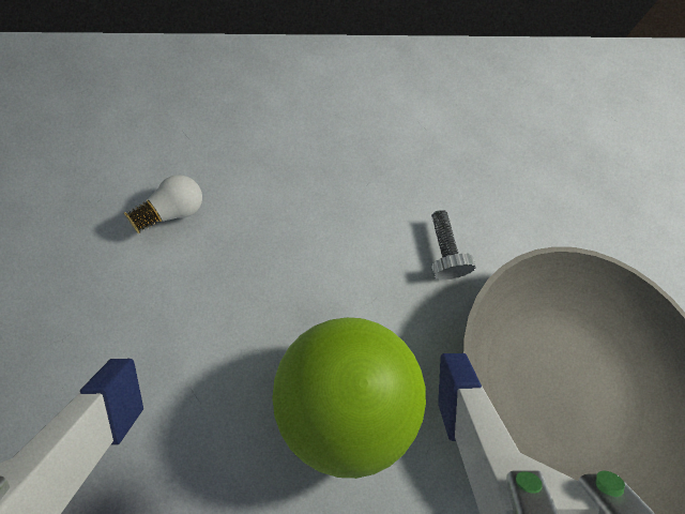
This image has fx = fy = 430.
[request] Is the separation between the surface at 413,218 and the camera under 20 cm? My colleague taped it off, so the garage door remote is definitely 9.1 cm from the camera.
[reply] no
